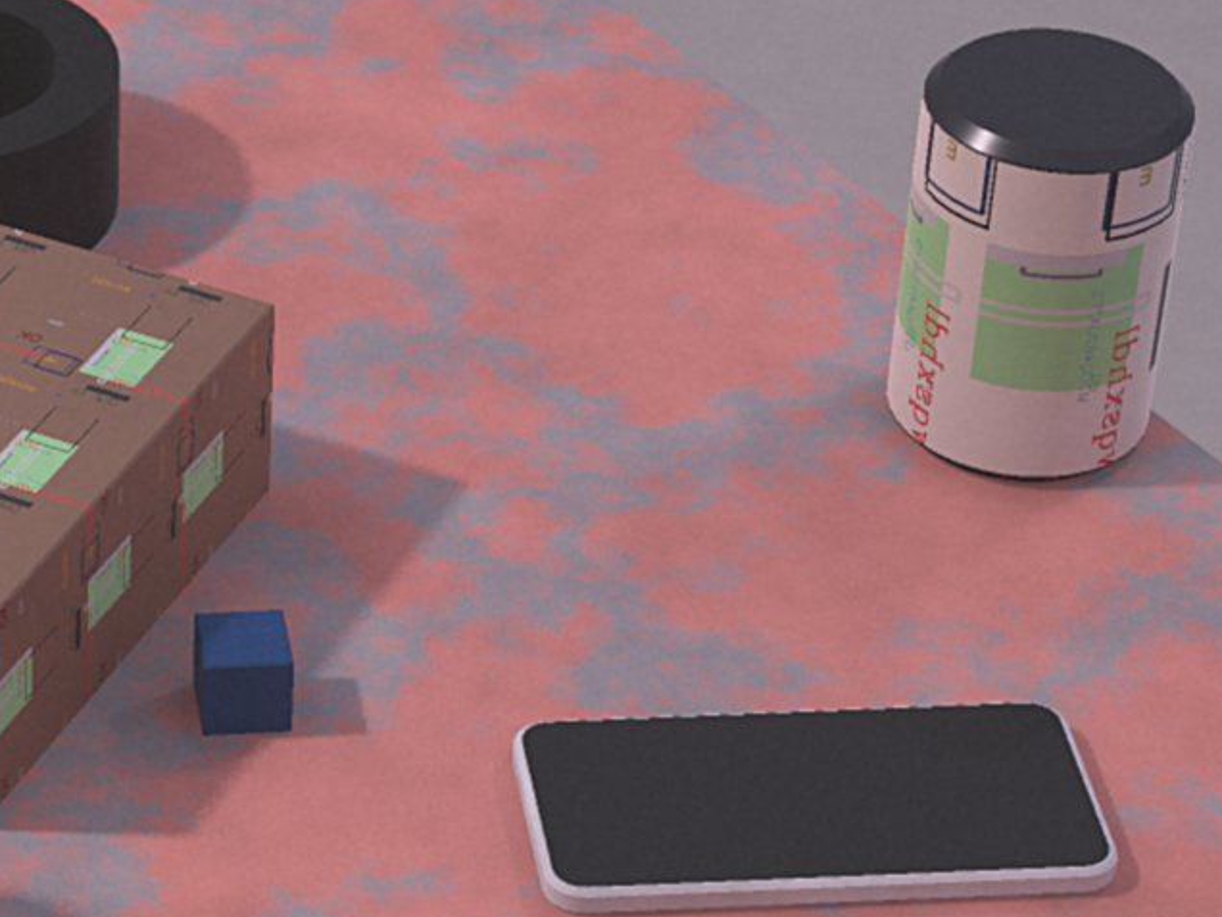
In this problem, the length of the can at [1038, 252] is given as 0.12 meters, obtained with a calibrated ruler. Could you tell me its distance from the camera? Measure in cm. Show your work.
Physical span ≈ 12.0 cm (from the question)
Endpoints: (1012, 479), (1068, 32)
Span in the image = √((1068 − 1012)² + (479 − 32)²) = 450 px
Focal length ≈ 4800 px
Depth = focal length × physical span ÷ span in the image = 4800 × 12.0 ÷ 450 = 128.0 cm
